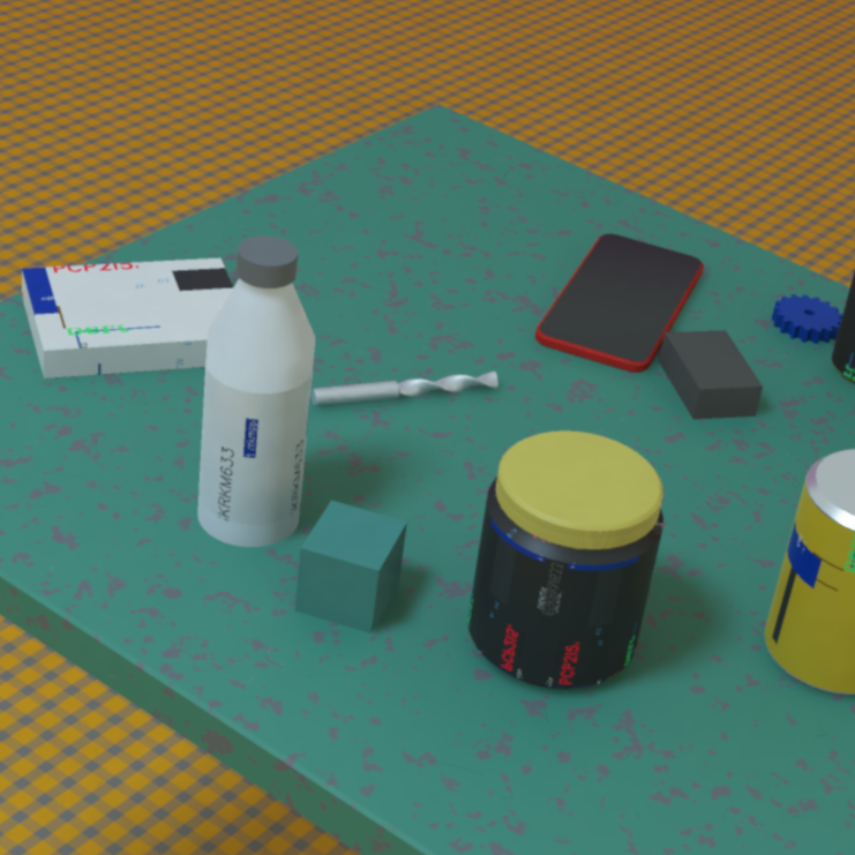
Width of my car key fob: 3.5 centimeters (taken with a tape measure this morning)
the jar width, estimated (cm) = 8.7
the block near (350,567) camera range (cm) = 98.5
